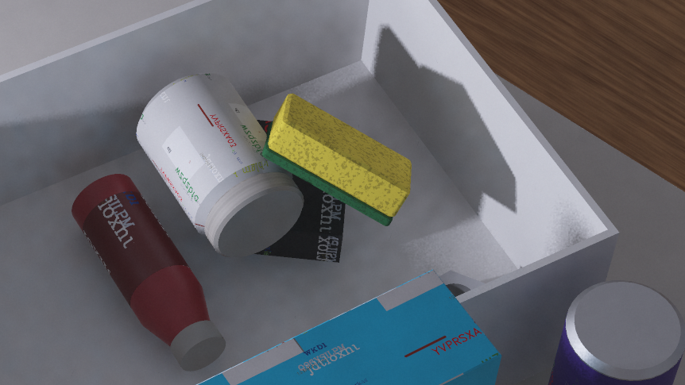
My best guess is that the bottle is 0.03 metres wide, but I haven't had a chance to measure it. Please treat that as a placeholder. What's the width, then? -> ~0.04 metres
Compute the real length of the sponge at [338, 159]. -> ~0.09 metres
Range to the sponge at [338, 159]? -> ~1.47 metres
